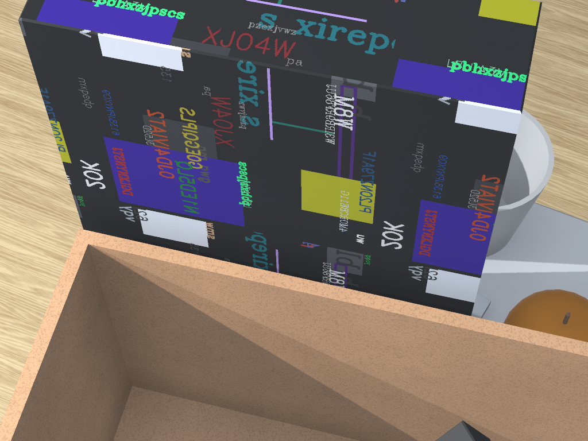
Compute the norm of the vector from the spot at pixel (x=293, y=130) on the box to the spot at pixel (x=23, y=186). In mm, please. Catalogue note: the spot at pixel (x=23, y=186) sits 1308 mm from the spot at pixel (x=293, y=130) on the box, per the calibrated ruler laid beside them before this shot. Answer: 1308
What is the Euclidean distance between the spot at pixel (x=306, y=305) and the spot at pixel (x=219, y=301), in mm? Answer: 46
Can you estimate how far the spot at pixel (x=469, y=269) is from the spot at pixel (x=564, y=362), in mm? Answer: 61
